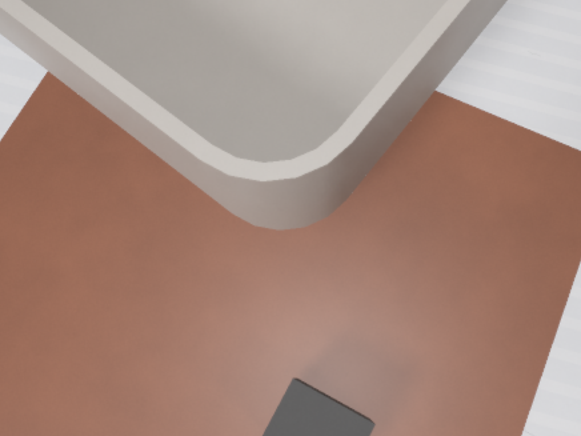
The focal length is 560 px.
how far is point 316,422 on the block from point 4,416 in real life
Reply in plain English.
The Euclidean distance from point 316,422 on the block to point 4,416 measures 13.5 cm.
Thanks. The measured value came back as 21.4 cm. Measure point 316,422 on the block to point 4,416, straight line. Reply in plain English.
Point 316,422 on the block and point 4,416 are 21.4 cm apart.
